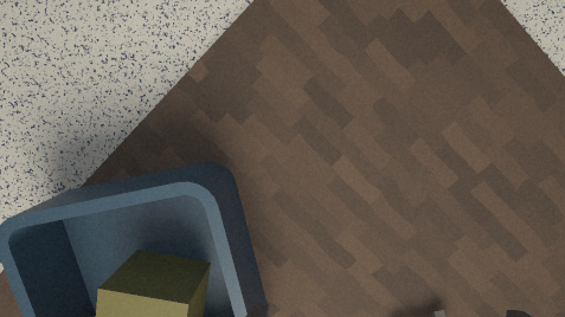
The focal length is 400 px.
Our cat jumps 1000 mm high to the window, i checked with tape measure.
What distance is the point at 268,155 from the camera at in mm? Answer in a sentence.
Measured from the camera, the point at 268,155 is 216 mm away.
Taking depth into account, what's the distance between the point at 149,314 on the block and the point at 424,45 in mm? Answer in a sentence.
The vector from the point at 149,314 on the block to the point at 424,45 has a length of 186 mm.
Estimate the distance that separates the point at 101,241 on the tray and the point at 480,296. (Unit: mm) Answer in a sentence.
Between the point at 101,241 on the tray and the point at 480,296, the distance is 217 mm.
